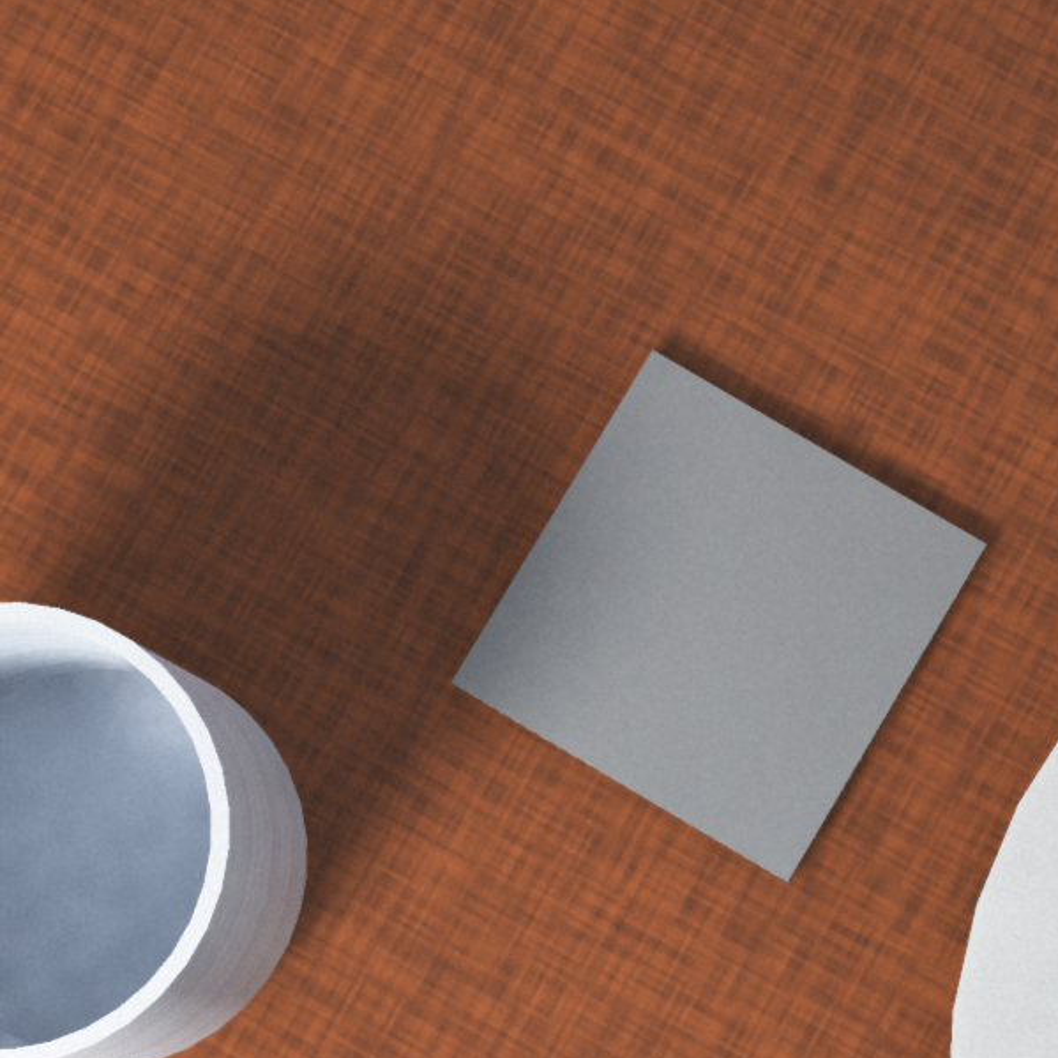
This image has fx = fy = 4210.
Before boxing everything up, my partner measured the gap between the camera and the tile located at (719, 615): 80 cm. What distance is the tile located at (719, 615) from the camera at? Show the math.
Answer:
Distance = 80.0 cm, as given
Answer: 80.0 cm
